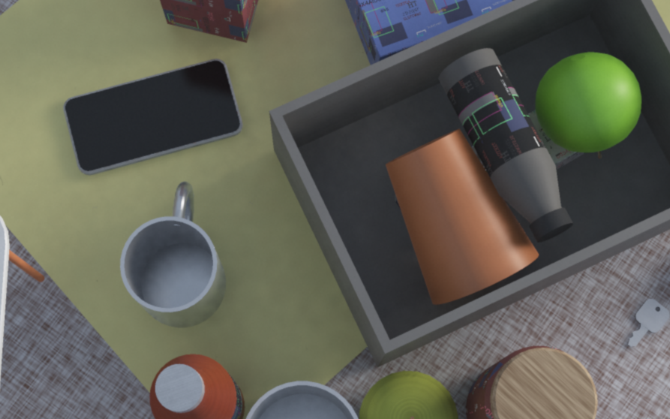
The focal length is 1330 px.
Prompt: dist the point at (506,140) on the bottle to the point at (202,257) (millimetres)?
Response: 271 millimetres.

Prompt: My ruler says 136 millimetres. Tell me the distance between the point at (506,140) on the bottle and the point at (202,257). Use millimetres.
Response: 136 millimetres.

